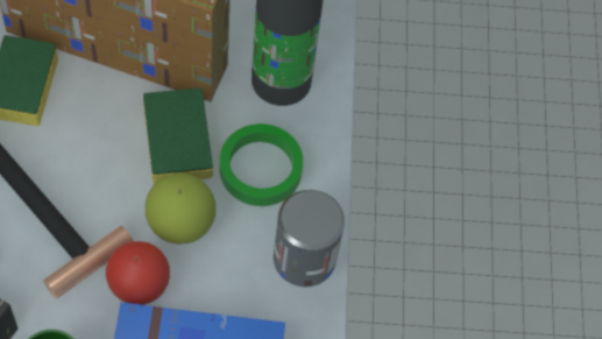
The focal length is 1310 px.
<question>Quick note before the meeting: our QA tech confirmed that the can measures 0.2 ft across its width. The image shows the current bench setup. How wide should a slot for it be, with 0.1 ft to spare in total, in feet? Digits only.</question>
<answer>0.3</answer>
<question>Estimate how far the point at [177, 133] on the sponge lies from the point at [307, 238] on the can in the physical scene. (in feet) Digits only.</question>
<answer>0.7</answer>
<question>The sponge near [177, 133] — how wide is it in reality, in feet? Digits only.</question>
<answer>0.2</answer>
